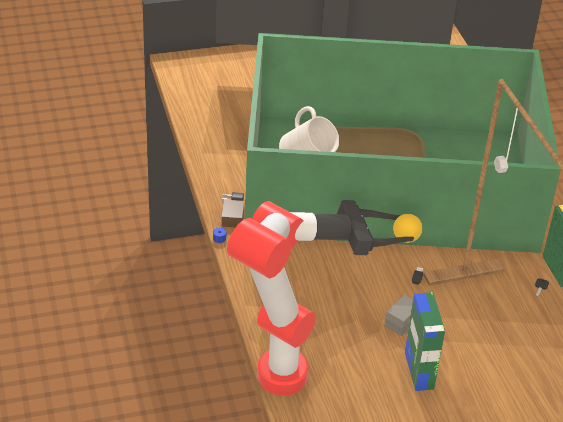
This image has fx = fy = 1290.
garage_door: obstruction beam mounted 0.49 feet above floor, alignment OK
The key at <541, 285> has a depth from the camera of 8.3 feet.
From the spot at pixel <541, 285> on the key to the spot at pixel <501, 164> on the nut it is 1.2 feet.
